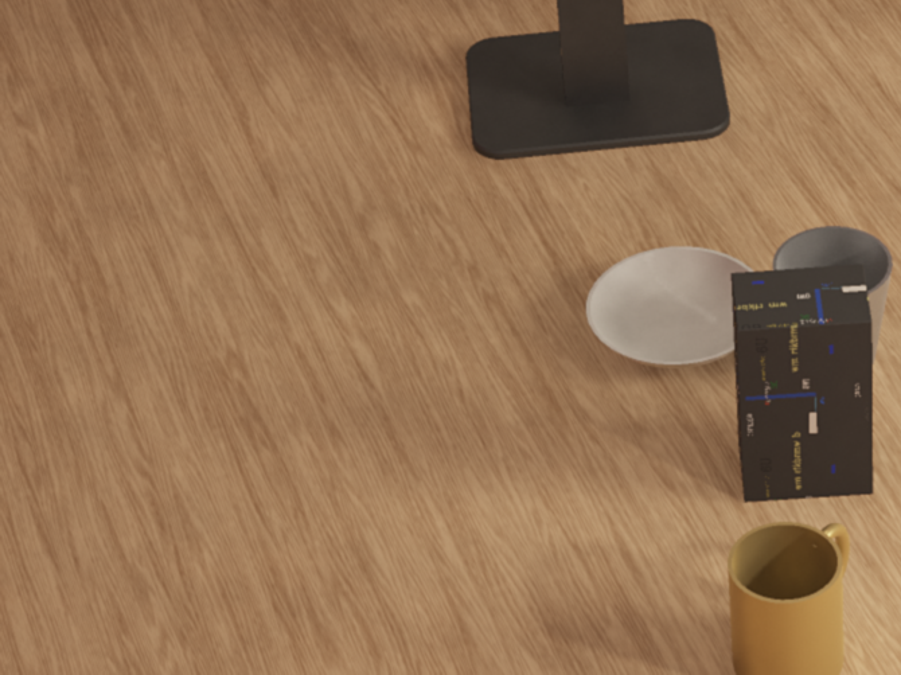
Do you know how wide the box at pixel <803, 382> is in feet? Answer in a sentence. Edge to edge, the box at pixel <803, 382> spans 0.3 feet.
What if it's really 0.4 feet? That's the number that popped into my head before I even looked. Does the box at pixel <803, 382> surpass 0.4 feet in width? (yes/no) No.
